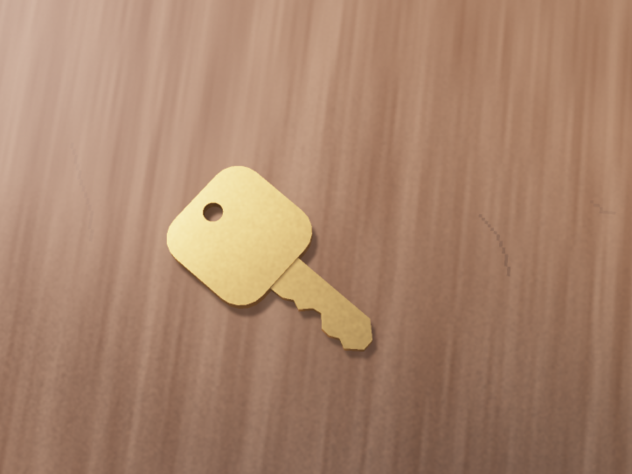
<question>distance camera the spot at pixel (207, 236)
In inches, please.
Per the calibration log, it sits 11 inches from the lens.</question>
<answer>No need to estimate: it's 11 inches.</answer>
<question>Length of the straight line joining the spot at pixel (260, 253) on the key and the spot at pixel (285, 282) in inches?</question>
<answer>0.3 inches</answer>
